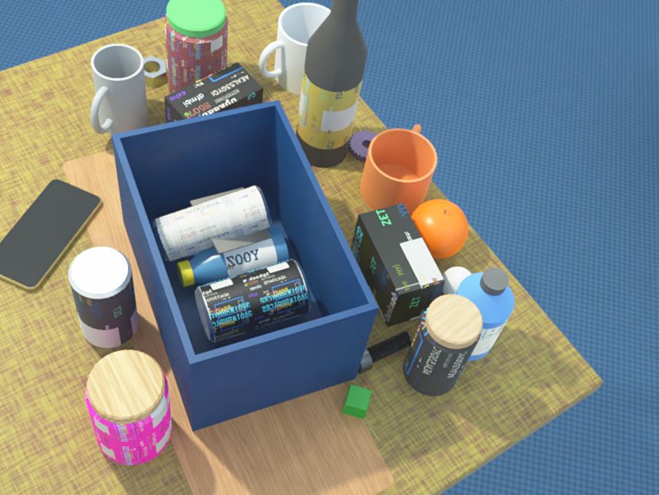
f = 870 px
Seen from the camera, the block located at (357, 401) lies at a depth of 99.1 centimetres.
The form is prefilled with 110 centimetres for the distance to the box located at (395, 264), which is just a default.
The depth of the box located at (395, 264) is 104.1 centimetres.
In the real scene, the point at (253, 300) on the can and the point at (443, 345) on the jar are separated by 21.7 centimetres, point to point.
